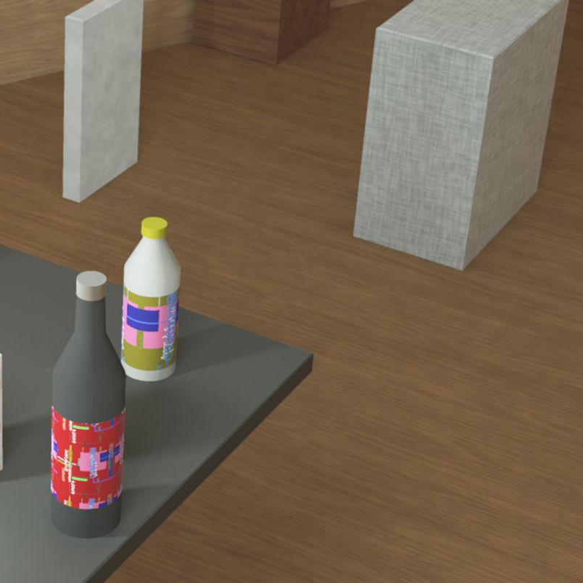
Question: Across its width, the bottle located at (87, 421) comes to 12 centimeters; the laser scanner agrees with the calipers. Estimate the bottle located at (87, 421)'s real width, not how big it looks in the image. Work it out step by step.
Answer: Actual size ≈ 12.0 cm, as given
So the width is 12.0 cm.
